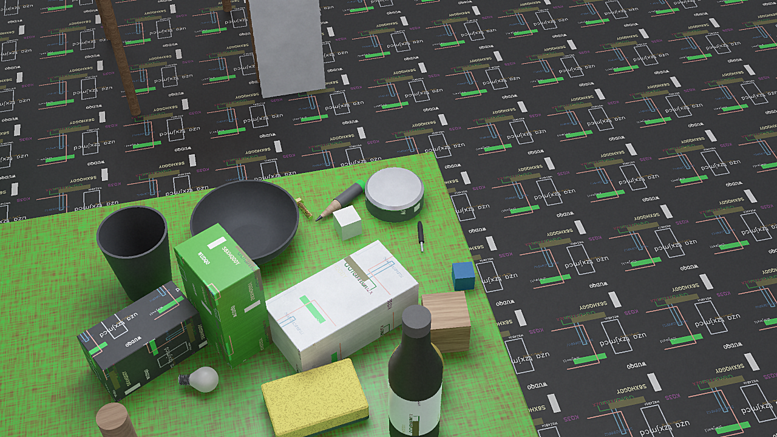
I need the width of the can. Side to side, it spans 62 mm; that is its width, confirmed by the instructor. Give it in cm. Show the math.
Real size = 6.2 cm (given)
Answer: 6.2 cm
